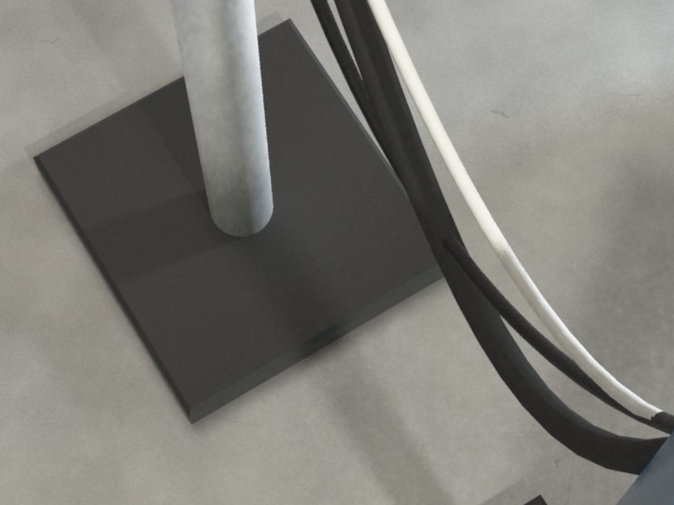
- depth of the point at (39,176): 65.5 cm
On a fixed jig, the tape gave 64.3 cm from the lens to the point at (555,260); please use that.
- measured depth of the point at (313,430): 61.9 cm
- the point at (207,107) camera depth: 52.5 cm
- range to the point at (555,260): 64.3 cm
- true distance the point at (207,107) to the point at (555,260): 17.9 cm
